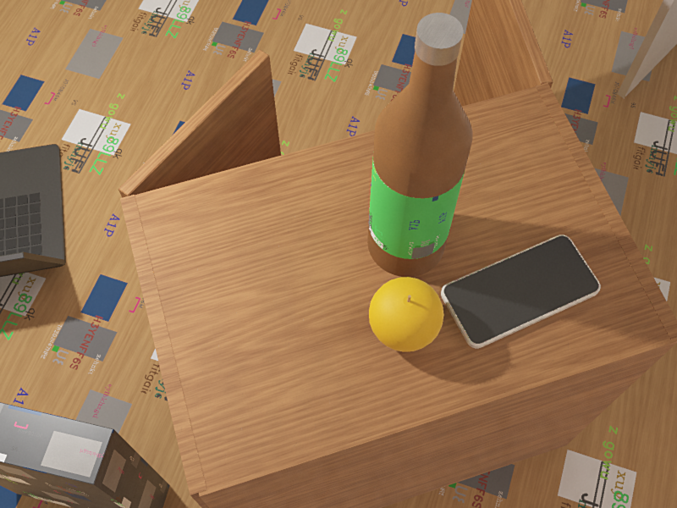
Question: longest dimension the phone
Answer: 0.141 m

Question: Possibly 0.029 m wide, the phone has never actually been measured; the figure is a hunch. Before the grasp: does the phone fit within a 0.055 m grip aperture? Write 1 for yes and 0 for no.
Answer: 0

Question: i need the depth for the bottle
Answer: 0.605 m

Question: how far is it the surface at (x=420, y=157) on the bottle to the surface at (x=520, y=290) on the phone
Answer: 0.222 m

